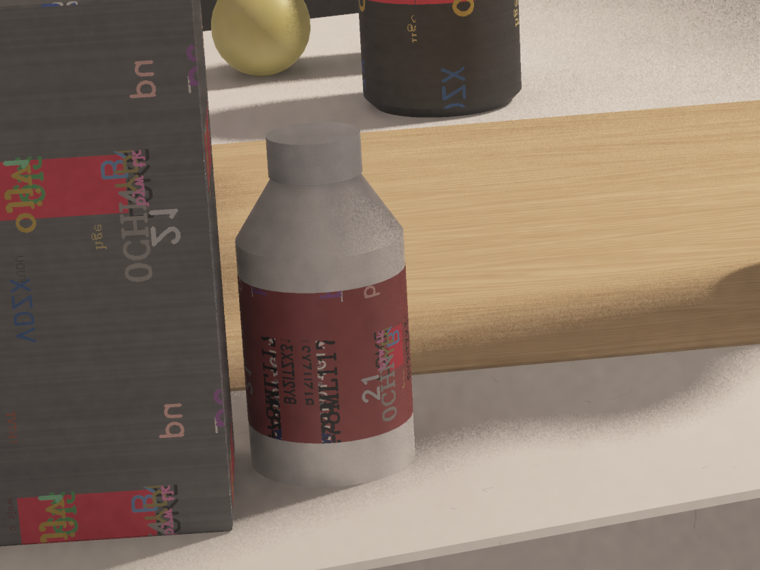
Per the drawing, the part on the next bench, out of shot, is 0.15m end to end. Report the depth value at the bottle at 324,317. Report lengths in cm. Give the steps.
Actual size ≈ 11.6 cm
Opposite edges: (312, 122), (334, 486)
Size in the image = √((334 - 312)² + (486 - 122)²) = 365 px
Focal length ≈ 2360 px
Depth = focal length · actual size / size in the image = 2360 · 11.6 / 365 = 75.0 cm
